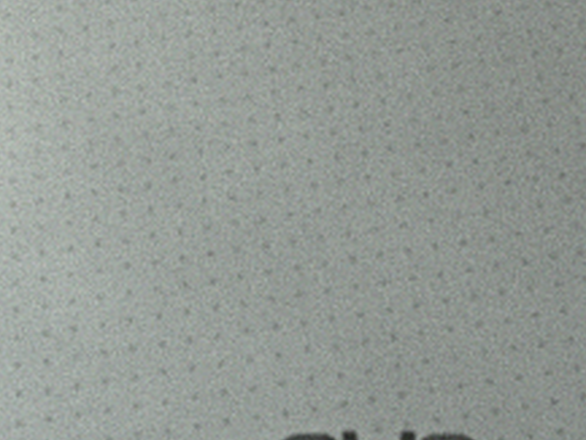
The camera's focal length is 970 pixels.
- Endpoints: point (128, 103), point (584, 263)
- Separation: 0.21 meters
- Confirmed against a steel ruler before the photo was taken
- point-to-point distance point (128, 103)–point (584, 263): 0.21 meters
